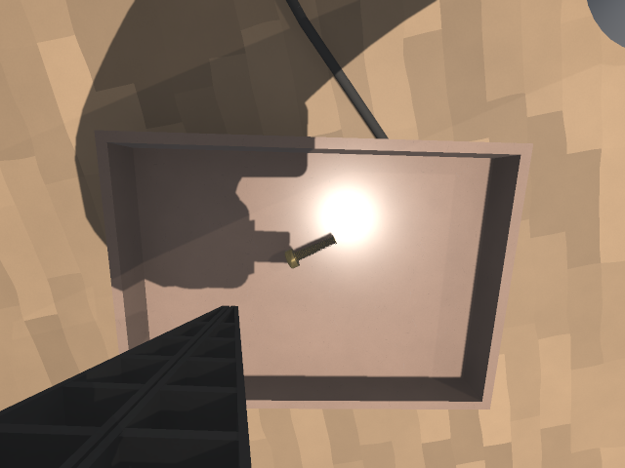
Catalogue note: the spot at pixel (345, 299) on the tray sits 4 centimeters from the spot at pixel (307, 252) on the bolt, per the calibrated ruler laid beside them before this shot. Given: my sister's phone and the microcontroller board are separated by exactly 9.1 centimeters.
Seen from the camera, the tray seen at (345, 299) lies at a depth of 17 centimeters.
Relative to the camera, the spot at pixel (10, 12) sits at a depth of 14 centimeters.
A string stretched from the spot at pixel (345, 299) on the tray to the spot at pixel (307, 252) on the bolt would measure 4 centimeters.
